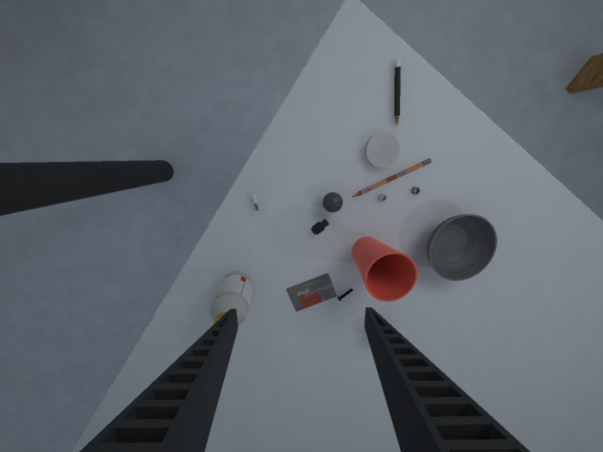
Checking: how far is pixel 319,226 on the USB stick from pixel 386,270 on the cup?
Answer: approx. 13.7 cm
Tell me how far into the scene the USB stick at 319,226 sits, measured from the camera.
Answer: approx. 44.4 cm
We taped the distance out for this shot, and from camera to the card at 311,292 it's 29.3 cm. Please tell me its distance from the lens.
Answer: 29.3 cm
